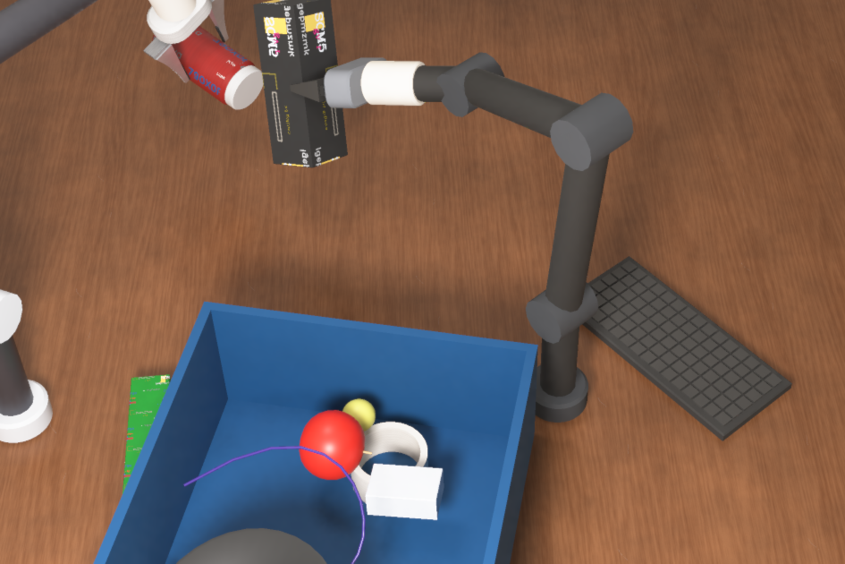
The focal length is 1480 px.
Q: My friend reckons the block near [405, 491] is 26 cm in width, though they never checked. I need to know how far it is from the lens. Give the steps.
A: Physical size ≈ 5.7 cm
Opposite edges: (403, 517), (406, 467)
Size in the image = sqrt((406 - 403)^2 + (517 - 467)^2) = 50 px
Distance from the camera = focal length * physical size / size in the image = 1480 * 5.7 / 50 = 168.7 cm
